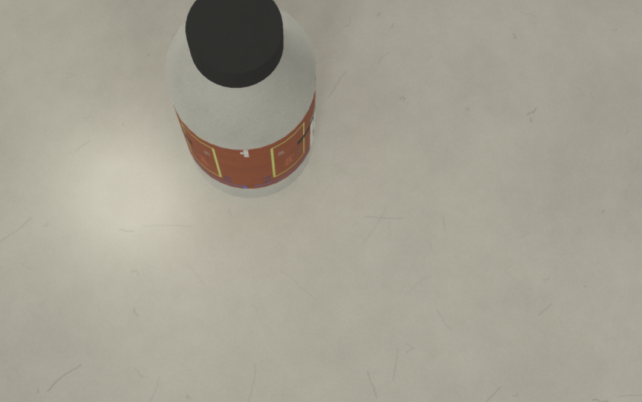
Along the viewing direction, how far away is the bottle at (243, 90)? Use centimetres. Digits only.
34.7
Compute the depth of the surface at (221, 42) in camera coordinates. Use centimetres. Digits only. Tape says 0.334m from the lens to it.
33.4
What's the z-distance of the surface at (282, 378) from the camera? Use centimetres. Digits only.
42.2
